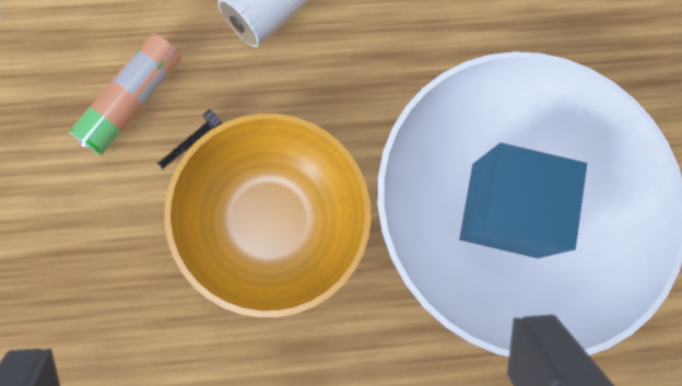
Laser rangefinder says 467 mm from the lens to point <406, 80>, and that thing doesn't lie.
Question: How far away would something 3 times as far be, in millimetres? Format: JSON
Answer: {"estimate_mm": 1401}

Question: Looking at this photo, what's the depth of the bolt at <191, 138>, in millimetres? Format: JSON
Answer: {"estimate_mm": 429}

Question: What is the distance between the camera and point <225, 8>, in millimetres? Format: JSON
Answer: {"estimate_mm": 434}

